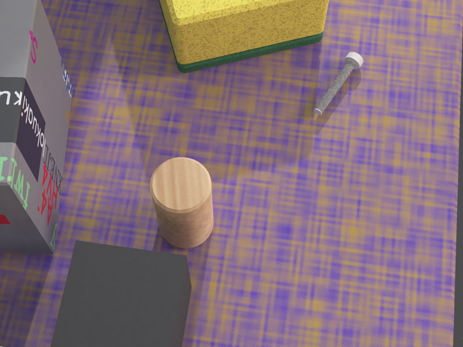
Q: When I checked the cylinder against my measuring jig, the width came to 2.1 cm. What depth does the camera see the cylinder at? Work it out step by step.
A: Actual span ≈ 2.1 cm, as given
Edges: (154, 208), (211, 197)
Span in the image = sqrt((211 - 154)^2 + (208 - 197)^2) = 58 px
Focal length ≈ 780 px
Depth = focal length * actual span / span in the image = 780 * 2.1 / 58 = 28.2 cm
